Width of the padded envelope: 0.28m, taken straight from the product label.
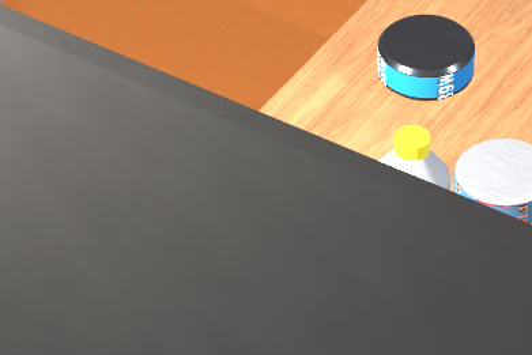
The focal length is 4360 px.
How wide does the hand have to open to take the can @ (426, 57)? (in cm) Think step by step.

Distance from the camera ≈ 381.0 cm
Edges: (377, 57), (474, 57)
Size in the image = 474 - 377 = 97 px
Physical size = distance from the camera × size in the image / focal length = 381.0 × 97 / 4360 = 8.5 cm
